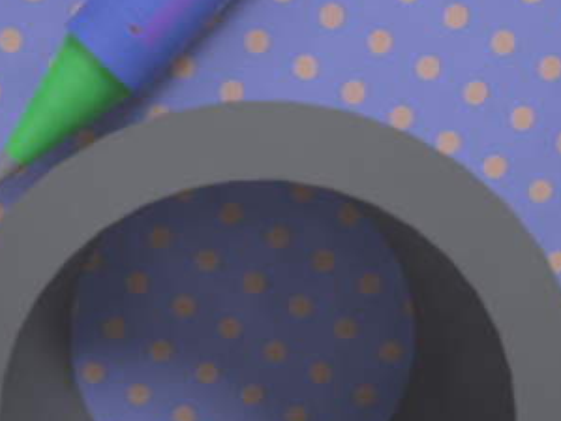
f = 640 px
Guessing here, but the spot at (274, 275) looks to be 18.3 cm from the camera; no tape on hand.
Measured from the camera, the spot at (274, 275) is 14 cm away.
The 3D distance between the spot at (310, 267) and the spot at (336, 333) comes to 1.6 cm.
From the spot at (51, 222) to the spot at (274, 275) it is 6.2 cm.
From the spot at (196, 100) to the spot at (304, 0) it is 3 cm.
